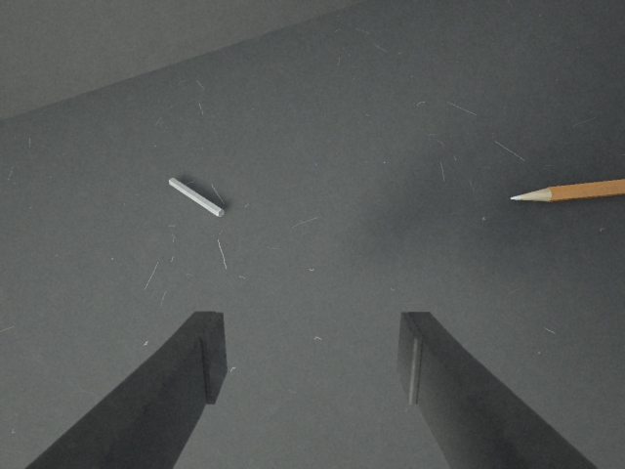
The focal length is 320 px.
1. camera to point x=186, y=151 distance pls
0.268 m
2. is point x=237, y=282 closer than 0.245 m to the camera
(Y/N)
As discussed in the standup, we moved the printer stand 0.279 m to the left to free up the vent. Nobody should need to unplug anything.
Y
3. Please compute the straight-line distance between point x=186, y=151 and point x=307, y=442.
0.232 m
